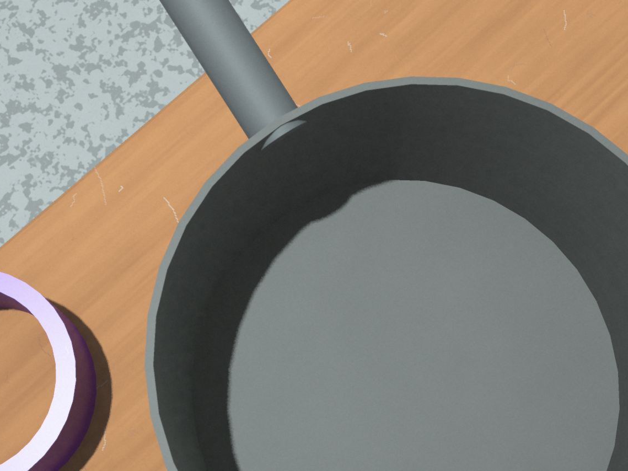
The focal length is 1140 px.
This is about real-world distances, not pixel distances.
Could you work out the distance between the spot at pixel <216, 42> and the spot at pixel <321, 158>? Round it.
3 inches.
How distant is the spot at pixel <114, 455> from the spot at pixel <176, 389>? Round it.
3 inches.
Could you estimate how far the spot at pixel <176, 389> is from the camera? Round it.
18 inches.
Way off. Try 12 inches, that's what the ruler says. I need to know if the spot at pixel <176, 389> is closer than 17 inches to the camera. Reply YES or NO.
YES.
